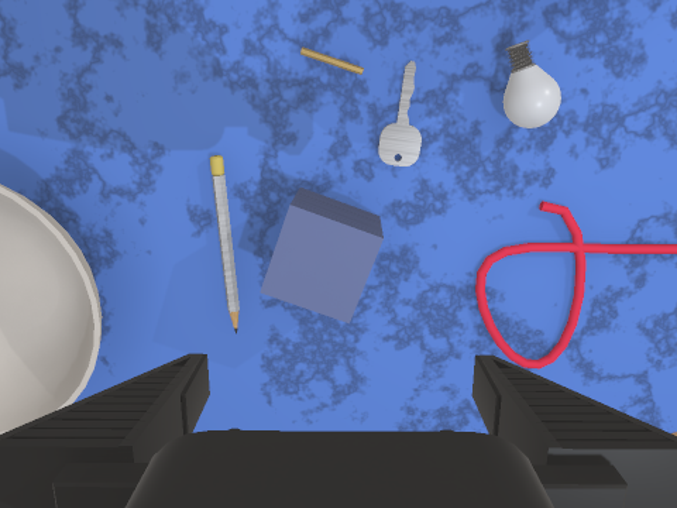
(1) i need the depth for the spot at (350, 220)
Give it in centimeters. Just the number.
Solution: 26.6
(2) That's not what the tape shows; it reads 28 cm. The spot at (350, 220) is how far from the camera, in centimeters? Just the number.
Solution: 28
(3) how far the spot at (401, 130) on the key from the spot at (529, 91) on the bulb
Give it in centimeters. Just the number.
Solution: 6.9
